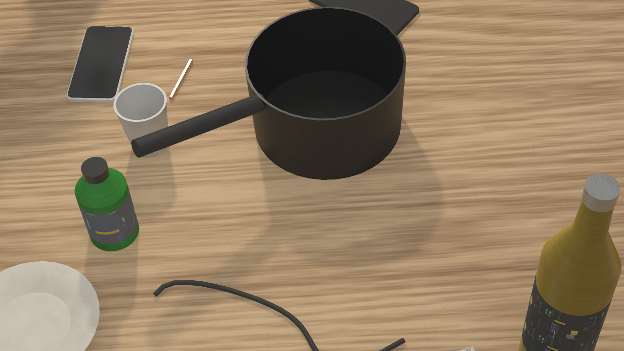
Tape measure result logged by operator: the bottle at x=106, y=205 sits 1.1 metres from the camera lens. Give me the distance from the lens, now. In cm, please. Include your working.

Depth ≈ 110.0 cm (your figure)
There's nothing to calculate: the depth is 110.0 cm.
